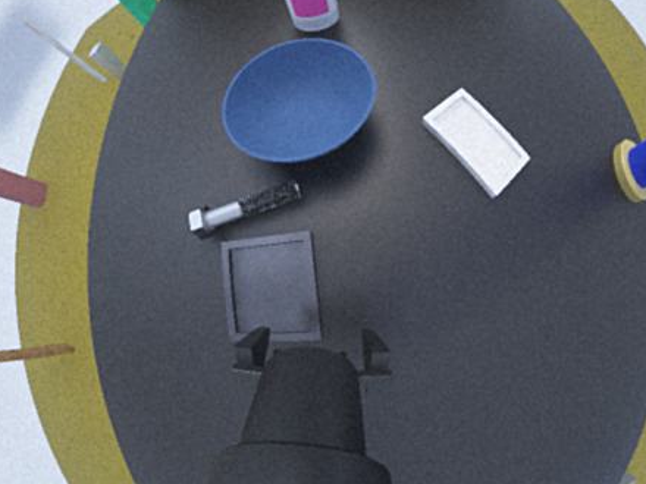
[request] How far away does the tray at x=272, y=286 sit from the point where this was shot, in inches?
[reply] 10
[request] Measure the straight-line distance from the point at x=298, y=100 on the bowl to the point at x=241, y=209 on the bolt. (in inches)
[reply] 5.6
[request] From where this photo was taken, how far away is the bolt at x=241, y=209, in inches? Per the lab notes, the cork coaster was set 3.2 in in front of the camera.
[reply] 9.7
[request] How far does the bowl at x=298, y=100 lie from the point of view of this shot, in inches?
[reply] 10.7
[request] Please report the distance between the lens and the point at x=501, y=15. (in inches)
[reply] 9.7
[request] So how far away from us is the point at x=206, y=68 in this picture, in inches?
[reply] 12.3
